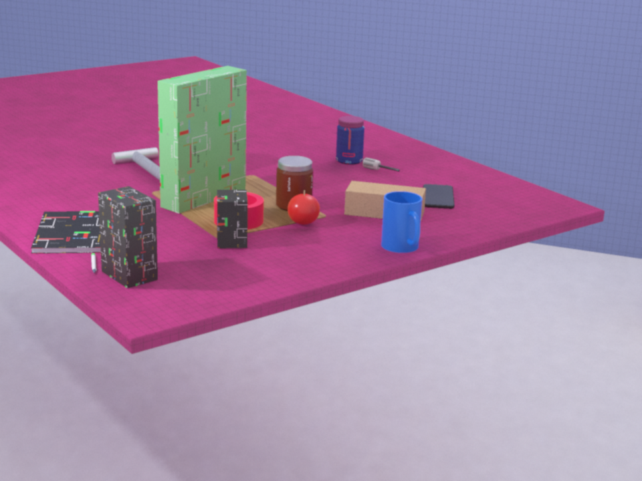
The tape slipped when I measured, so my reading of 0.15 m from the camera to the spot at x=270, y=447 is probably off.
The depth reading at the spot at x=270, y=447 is 3.04 m.
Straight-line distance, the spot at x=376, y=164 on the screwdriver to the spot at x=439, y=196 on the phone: 0.24 m.
